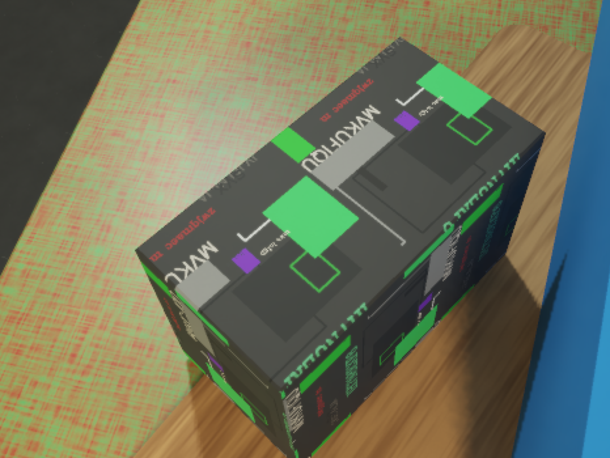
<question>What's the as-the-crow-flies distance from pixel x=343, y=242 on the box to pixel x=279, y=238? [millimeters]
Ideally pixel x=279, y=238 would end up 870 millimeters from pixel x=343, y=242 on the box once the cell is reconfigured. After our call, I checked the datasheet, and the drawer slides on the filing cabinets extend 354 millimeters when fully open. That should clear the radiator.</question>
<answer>18</answer>
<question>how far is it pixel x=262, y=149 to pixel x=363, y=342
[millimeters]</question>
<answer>66</answer>
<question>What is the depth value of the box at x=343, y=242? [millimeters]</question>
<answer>225</answer>
